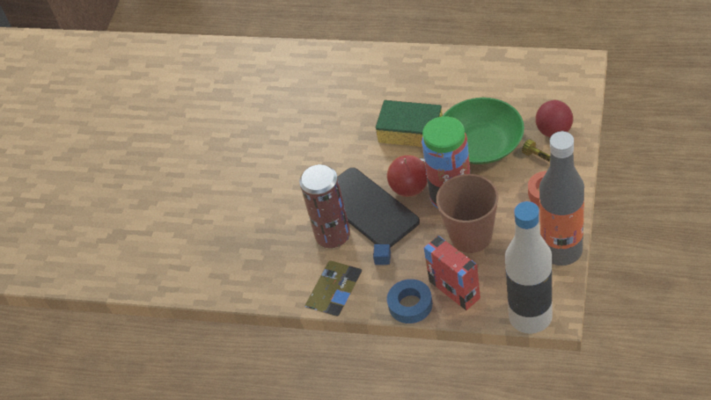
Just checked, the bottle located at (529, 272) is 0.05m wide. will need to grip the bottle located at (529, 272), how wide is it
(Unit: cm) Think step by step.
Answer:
Physical size ≈ 5.0 cm (given)
No estimate is needed, so the answer is 5.0 cm.
